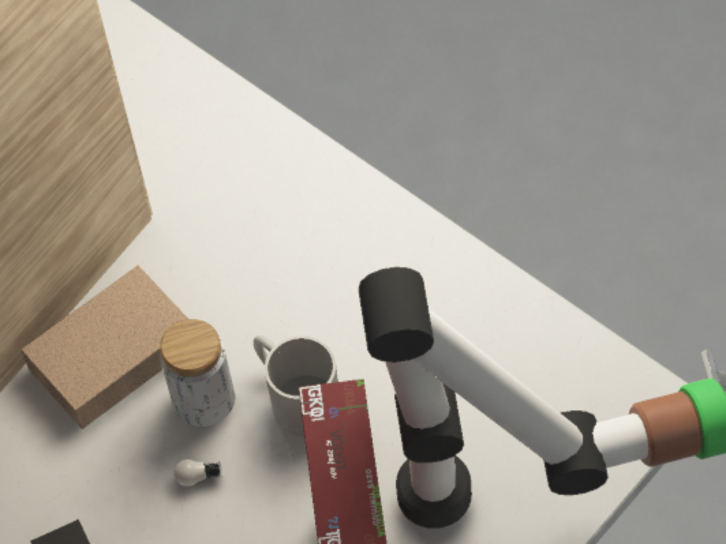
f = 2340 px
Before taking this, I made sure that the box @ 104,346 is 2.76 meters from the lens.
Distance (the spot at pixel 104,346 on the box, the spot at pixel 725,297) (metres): 1.54
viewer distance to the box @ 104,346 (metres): 2.76
